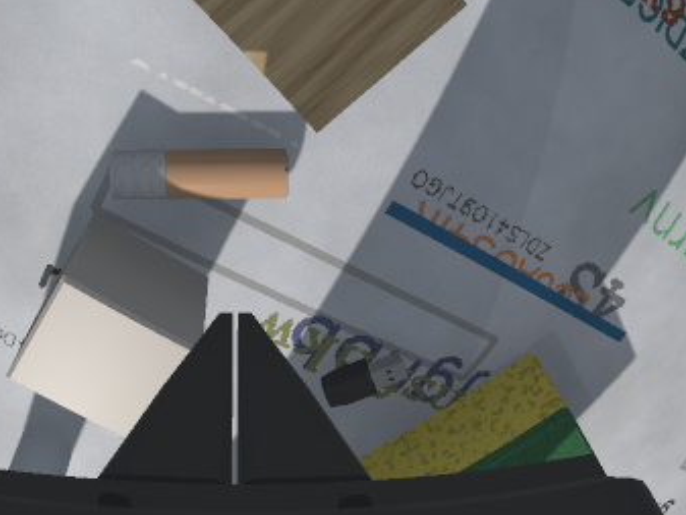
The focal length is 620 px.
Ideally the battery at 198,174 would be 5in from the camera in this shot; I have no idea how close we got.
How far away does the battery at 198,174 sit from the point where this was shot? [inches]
6in.
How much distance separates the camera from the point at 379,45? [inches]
5in.
